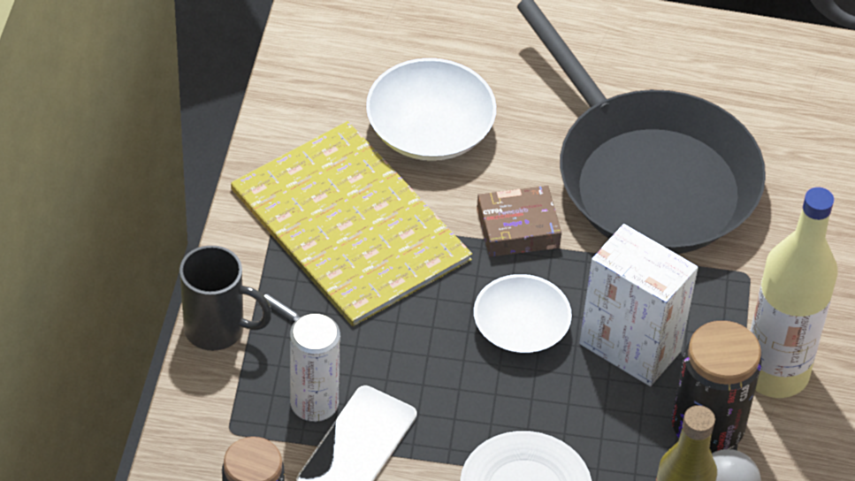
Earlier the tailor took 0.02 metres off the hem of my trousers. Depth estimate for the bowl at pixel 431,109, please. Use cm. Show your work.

Actual span ≈ 15.2 cm
Endpoints: (367, 109), (495, 109)
Span in the image = 495 - 367 = 128 px
Focal length ≈ 2620 px
Distance = focal length × actual span / span in the image = 2620 × 15.2 / 128 = 311.1 cm
